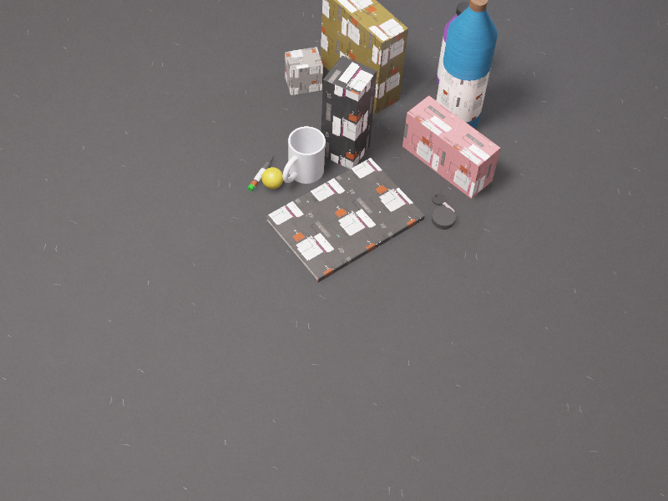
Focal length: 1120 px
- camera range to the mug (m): 2.01
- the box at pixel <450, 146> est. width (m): 0.11
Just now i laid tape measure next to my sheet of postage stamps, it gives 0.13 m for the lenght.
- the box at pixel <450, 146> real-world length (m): 0.2
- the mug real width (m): 0.06
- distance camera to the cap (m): 2.02
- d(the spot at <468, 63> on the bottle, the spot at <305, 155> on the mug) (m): 0.33
